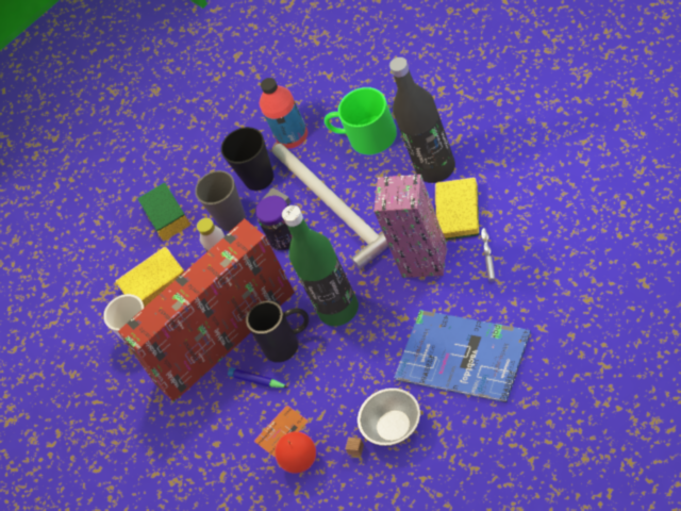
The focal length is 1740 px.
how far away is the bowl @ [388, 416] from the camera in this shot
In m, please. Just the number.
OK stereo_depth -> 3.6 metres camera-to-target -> 3.6
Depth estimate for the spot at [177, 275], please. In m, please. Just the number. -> 3.91
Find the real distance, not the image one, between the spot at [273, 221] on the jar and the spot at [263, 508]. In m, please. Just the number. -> 0.64
